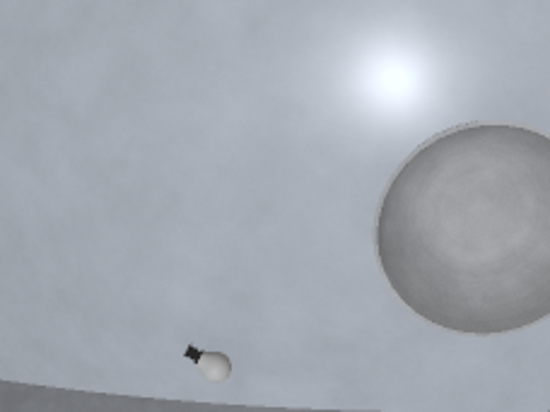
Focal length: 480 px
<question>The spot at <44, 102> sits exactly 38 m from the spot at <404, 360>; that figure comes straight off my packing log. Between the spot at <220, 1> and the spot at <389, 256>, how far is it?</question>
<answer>21.5cm</answer>
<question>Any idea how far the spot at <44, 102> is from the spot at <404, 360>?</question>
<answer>I think there's been a mix-up: it looks like 38.1cm, not 38 m.</answer>
